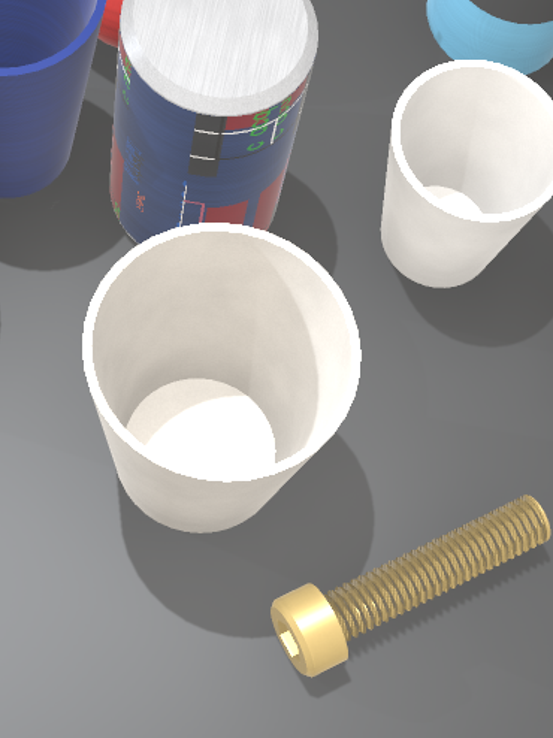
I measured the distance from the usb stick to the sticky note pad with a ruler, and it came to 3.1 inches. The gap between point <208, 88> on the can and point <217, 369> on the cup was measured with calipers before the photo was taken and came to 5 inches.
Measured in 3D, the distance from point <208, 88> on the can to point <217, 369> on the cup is 5 inches.
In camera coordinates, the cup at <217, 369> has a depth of 27 inches.
